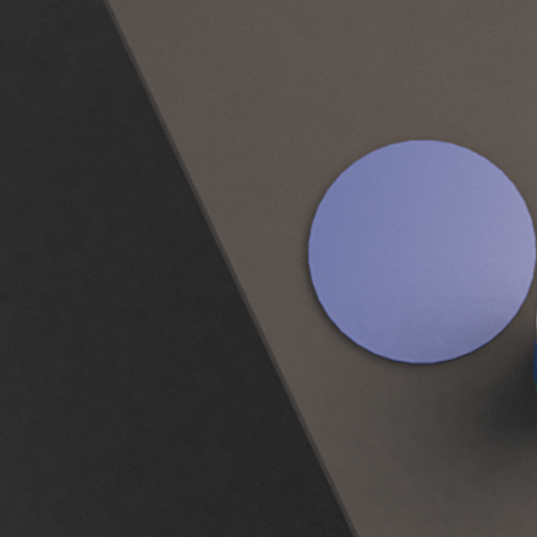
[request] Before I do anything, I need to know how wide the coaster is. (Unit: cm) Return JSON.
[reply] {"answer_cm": 9.7}
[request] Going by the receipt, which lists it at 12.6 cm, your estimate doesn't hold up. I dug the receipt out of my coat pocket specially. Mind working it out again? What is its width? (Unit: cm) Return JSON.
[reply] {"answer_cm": 12.6}
